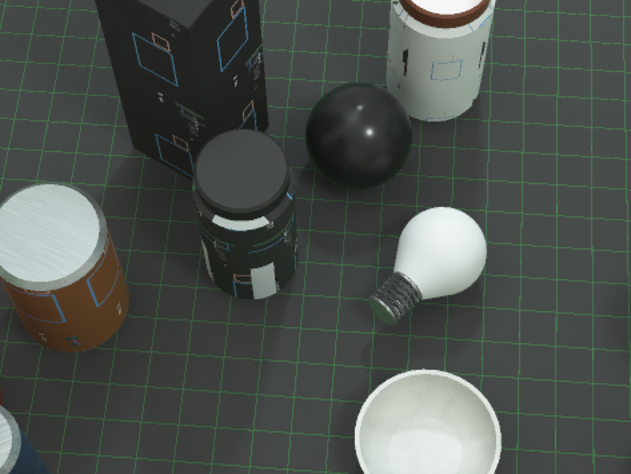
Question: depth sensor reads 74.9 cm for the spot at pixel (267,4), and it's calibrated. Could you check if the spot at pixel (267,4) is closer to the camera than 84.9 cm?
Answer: yes

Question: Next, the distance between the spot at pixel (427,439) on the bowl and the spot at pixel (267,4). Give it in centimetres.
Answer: 25.9

